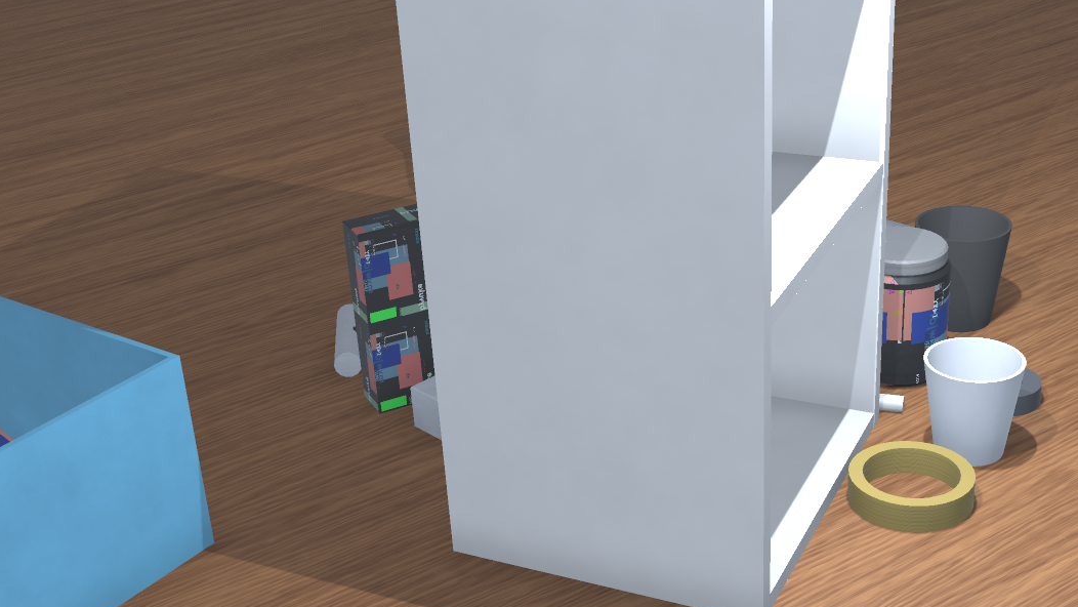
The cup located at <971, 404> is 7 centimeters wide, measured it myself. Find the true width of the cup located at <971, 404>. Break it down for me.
Real span = 7.0 cm (your figure)
No estimate is needed, so the answer is 7.0 cm.
